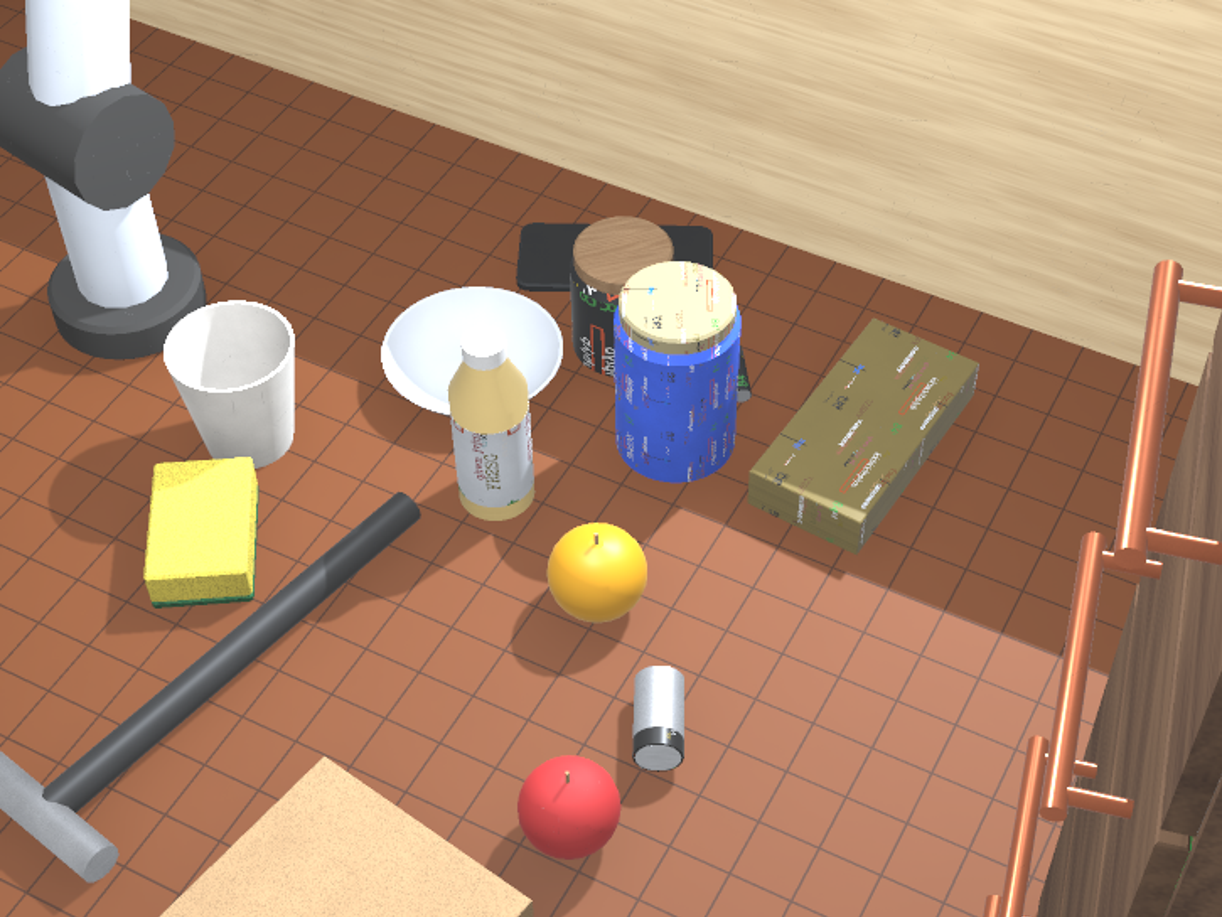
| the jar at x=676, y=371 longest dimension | 6.3in |
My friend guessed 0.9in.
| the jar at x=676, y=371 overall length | 6.3in |
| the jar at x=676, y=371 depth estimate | 52in |
